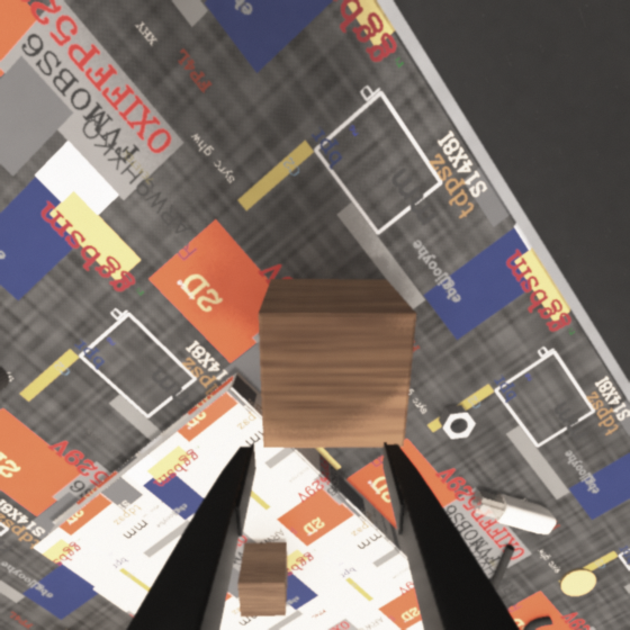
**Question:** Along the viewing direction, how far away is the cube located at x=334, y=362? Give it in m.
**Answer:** 0.152

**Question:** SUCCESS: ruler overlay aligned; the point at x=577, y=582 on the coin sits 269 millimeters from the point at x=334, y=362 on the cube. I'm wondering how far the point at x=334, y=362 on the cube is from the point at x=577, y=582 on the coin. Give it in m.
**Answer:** 0.269

